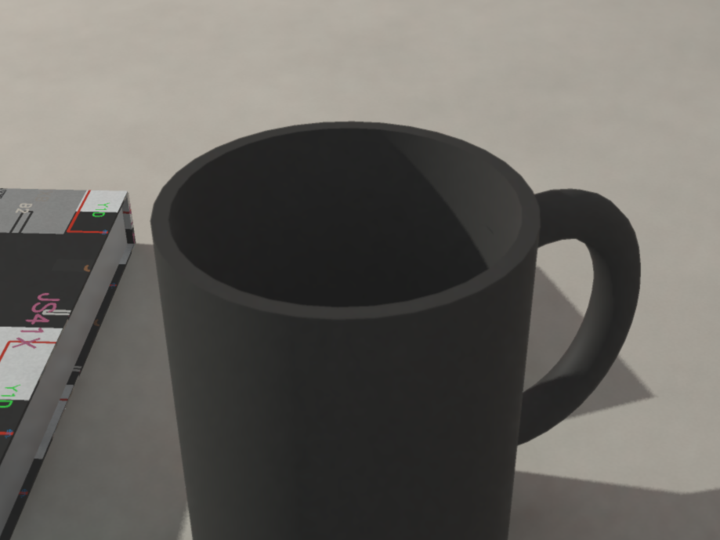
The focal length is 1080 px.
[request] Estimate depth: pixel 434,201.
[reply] about 0.21 metres
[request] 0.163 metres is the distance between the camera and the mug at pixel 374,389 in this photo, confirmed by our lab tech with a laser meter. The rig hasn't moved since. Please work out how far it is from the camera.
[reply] 0.163 metres
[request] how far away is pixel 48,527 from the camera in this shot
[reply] about 0.237 metres
